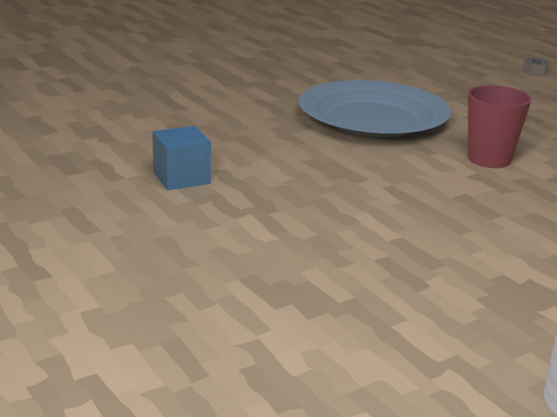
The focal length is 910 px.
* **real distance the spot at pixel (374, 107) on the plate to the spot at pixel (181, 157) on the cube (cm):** 33
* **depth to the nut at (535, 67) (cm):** 129
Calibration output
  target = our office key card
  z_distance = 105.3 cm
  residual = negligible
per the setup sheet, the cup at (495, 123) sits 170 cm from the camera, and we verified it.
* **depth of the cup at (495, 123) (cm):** 170
